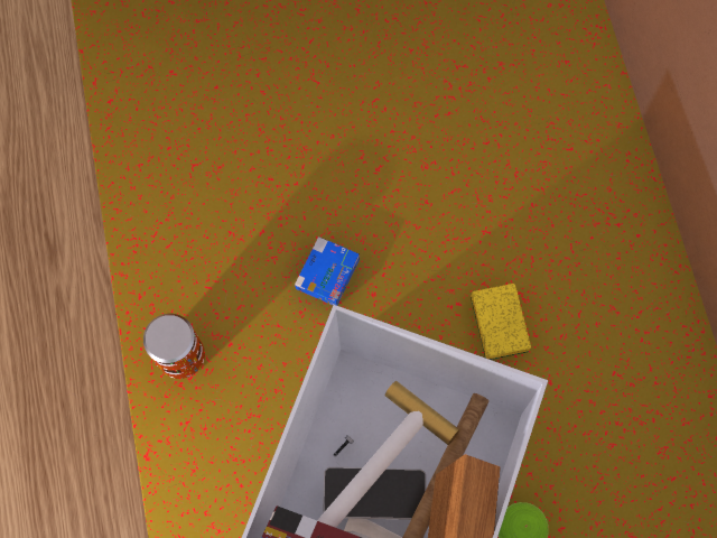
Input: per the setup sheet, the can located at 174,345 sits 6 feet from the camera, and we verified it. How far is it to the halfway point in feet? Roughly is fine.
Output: 3 feet
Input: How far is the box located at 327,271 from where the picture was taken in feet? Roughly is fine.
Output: 6 feet
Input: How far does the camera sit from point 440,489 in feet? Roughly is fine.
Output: 6 feet
